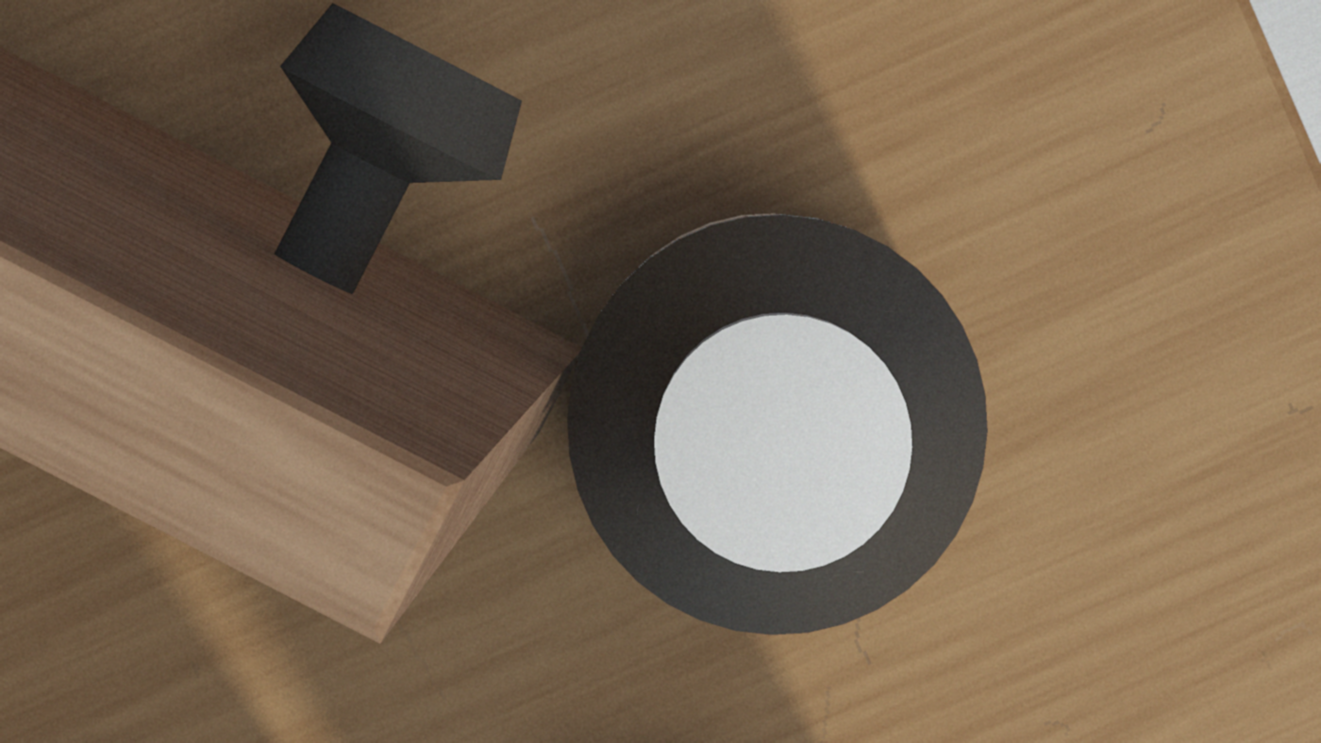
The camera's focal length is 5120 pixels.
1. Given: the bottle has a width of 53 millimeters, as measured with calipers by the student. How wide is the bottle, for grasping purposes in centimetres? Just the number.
5.3
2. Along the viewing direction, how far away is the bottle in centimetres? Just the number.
60
